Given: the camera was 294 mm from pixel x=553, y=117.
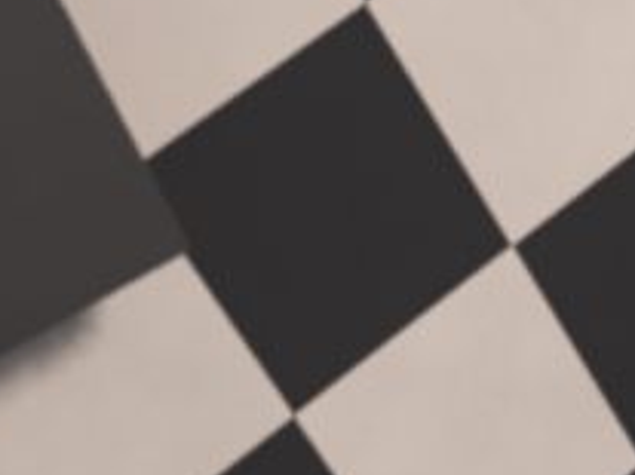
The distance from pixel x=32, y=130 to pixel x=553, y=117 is 140 mm.
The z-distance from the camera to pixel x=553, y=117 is 294 mm.
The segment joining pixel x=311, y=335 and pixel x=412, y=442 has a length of 35 mm.
